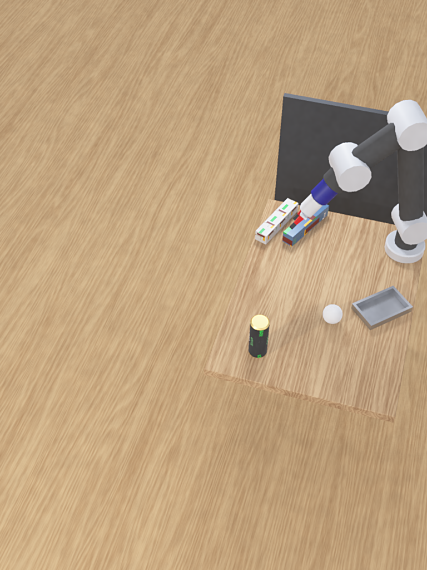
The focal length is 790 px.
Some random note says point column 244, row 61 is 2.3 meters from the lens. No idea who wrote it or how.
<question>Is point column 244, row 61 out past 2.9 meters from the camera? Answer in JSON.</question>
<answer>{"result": true}</answer>
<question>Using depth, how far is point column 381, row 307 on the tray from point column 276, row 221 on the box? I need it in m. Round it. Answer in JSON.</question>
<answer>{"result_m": 0.4}</answer>
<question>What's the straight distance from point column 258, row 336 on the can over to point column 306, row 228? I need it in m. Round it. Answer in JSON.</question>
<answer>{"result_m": 0.5}</answer>
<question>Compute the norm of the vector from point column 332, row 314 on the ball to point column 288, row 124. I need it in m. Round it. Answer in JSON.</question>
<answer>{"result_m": 0.7}</answer>
